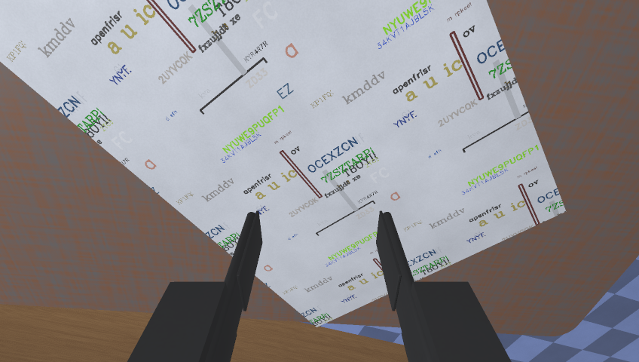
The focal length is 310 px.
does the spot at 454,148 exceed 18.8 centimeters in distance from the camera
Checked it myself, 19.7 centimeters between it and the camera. Yes
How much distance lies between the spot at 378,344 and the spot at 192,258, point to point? Approx. 166.1 centimeters
